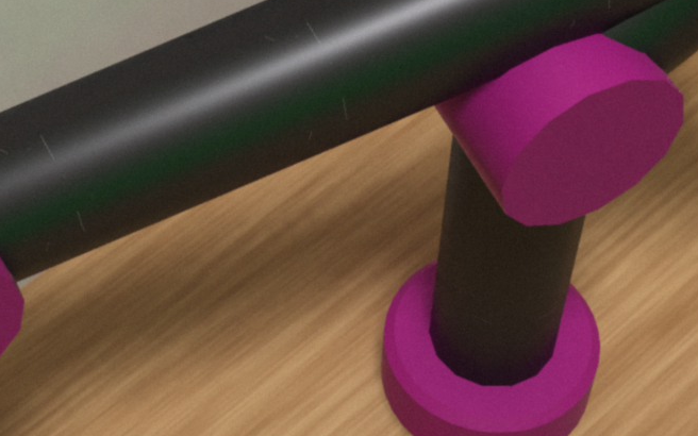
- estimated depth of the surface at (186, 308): 73 cm.
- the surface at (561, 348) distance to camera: 68.2 cm.
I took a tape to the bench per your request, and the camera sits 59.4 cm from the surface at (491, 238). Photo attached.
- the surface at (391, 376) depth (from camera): 68.3 cm.
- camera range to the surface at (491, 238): 59.4 cm.
